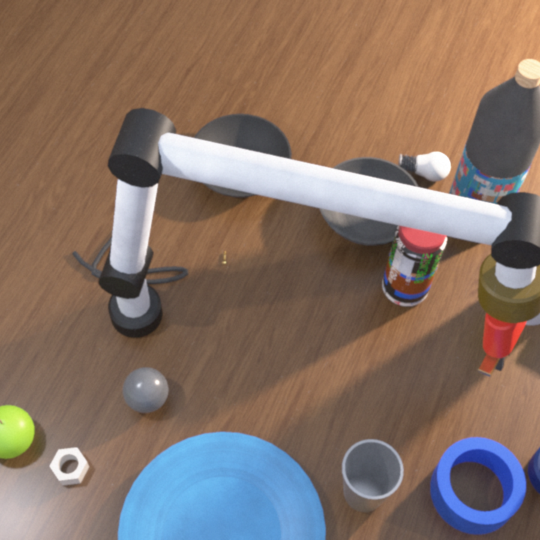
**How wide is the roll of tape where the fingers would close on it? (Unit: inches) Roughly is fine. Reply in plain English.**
About 4 inches.

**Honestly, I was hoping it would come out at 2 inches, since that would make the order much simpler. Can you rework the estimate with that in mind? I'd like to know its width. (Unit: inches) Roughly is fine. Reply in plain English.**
4 inches or so.

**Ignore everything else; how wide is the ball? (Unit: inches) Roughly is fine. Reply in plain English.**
It's about 2 inches across.

